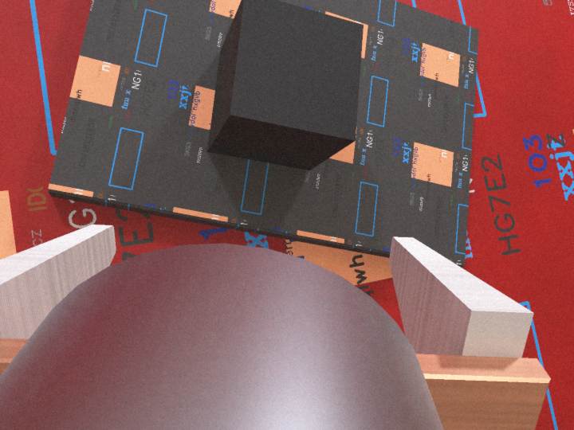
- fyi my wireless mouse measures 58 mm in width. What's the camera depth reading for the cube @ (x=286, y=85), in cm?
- 18.6 centimeters.
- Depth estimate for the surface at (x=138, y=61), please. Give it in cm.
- 21.9 centimeters.
